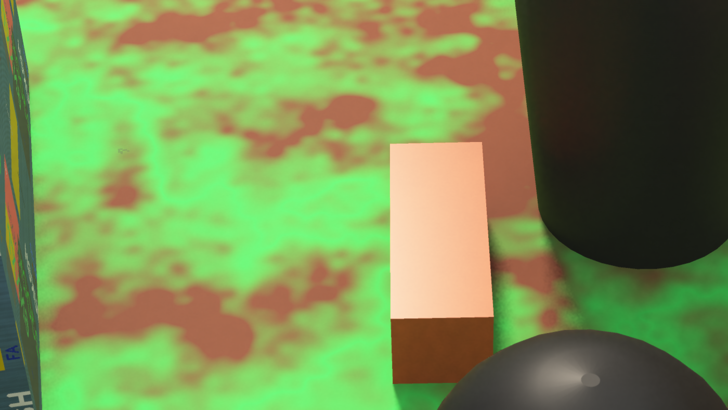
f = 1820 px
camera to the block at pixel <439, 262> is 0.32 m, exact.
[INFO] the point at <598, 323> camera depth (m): 0.329
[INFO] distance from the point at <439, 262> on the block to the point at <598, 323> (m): 0.033
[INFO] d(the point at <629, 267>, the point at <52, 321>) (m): 0.107
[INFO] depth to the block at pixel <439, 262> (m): 0.32
